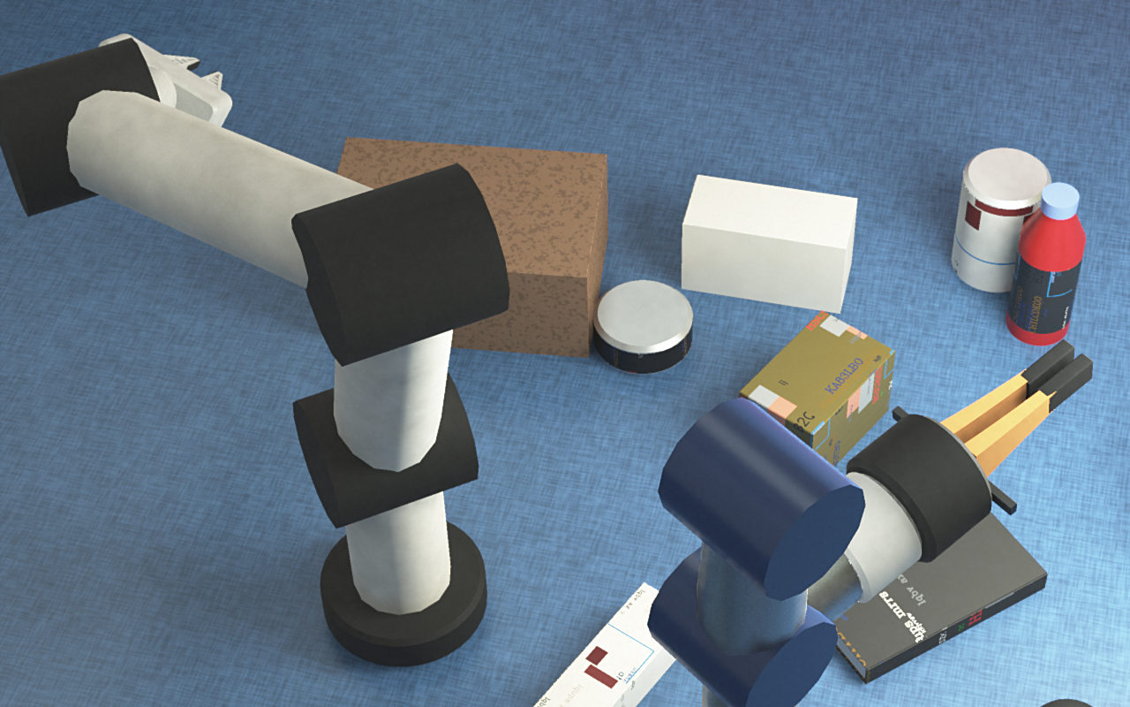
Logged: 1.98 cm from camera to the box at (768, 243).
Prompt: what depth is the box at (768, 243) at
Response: About 1.98 m, going by the photo. Is 1.98 cm a typo?

